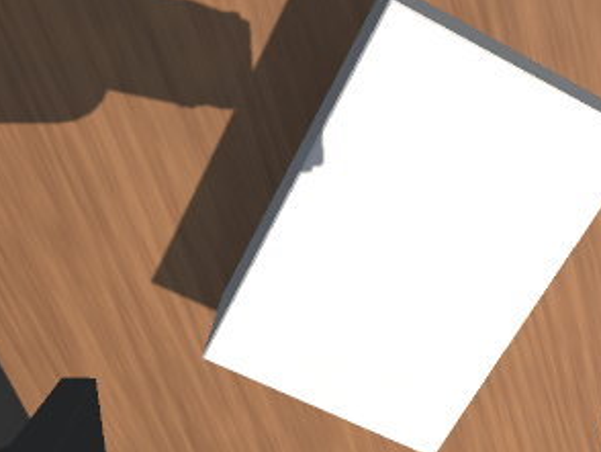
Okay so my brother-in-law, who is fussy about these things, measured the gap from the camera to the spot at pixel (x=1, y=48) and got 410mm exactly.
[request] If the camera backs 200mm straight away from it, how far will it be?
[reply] 610mm.
